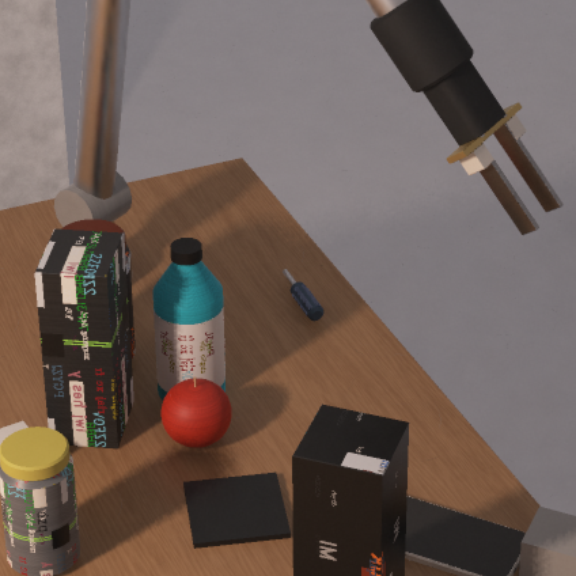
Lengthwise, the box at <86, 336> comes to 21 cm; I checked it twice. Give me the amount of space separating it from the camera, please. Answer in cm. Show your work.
Physical size = 21.0 cm (from the question)
Edges: (78, 230), (91, 445)
Apparent size = √((91 - 78)² + (445 - 230)²) = 215 px
Focal length ≈ 1890 px
Distance = focal length × physical size / apparent size = 1890 × 21.0 / 215 = 184.6 cm
